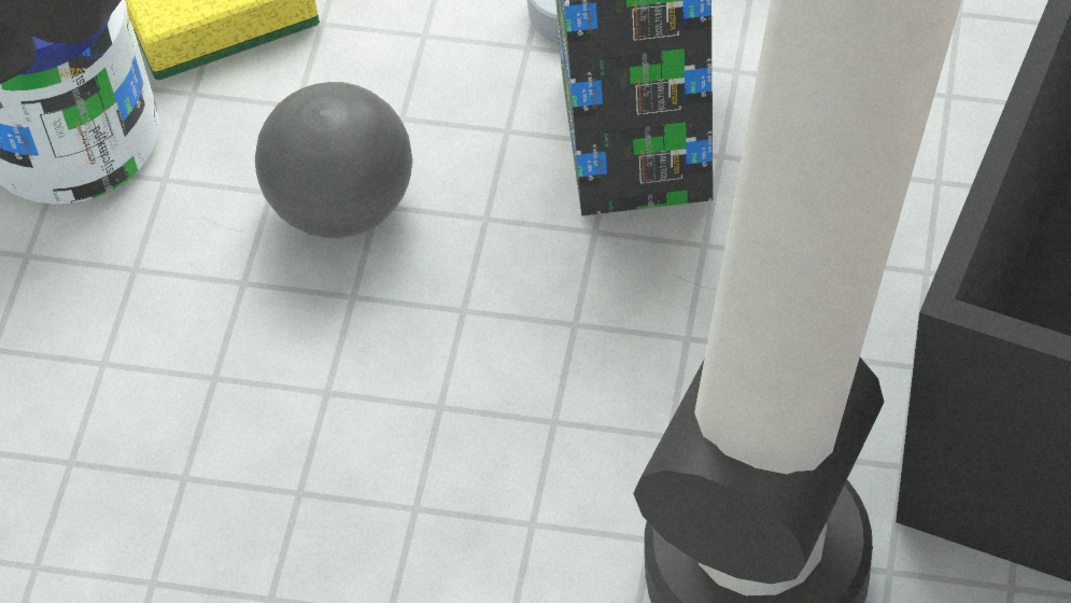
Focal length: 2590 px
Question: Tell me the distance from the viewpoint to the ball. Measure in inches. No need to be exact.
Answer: Roughly 46in from the viewpoint.

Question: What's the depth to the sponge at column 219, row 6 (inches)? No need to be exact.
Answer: Estimated at 50in.

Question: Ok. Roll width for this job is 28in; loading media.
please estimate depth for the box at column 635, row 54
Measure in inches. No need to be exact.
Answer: Approximately 45in.

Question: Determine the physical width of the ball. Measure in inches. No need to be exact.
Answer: I'd put it at 3in.

